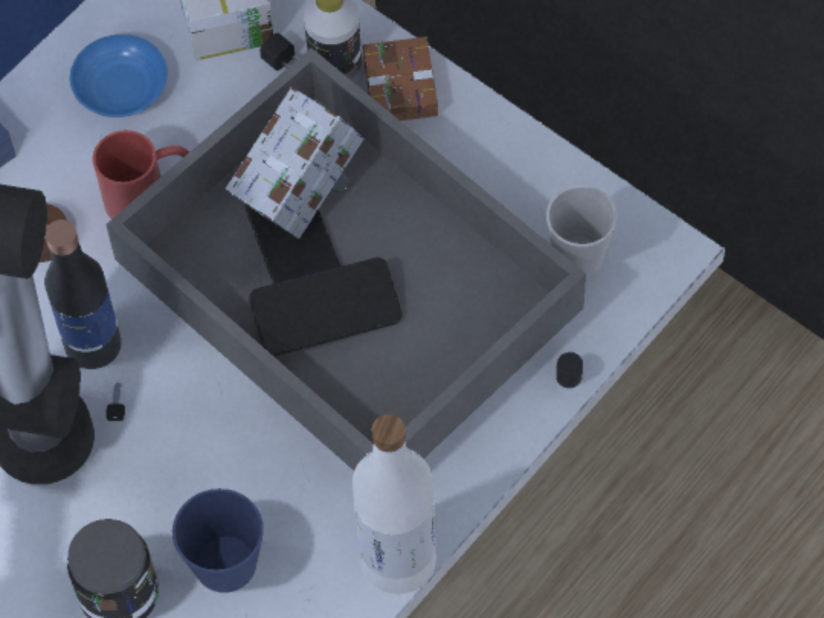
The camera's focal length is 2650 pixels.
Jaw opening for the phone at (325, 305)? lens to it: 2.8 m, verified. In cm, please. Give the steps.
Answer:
Distance = 280.0 cm (given)
Edge pixels: (316, 273), (334, 340)
Size in pixels = √((334 - 316)² + (340 - 273)²) = 69 px
Real size = distance × size in pixels / focal length = 280.0 × 69 / 2650 = 7.3 cm
